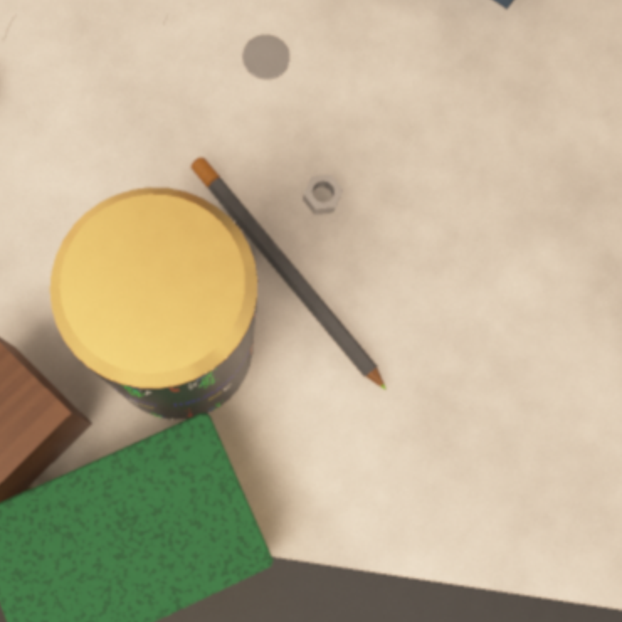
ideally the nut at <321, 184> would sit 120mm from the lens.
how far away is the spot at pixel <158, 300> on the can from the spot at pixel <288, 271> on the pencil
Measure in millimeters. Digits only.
130
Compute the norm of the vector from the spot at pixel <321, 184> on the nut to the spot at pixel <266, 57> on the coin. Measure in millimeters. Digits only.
70
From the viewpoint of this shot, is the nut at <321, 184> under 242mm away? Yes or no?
no
